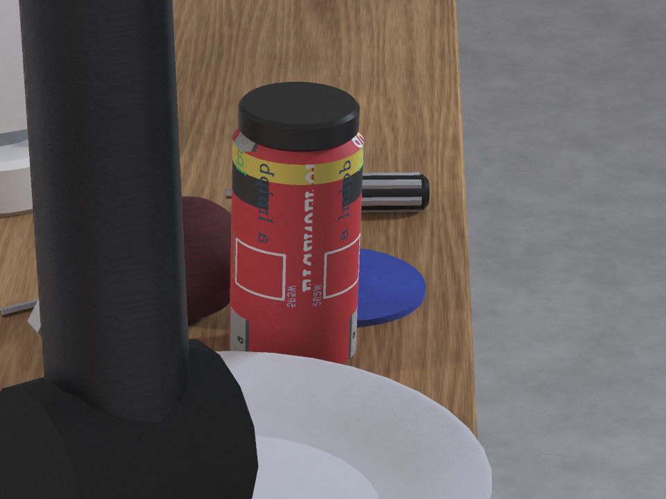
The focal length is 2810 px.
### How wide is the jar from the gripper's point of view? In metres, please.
It's about 0.07 meters across.

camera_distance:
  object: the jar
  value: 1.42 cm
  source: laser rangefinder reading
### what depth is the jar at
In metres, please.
That 1.42 cm doesn't fit this picture. I'd estimate 1.42 meters.

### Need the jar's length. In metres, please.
Estimated 0.14 meters.

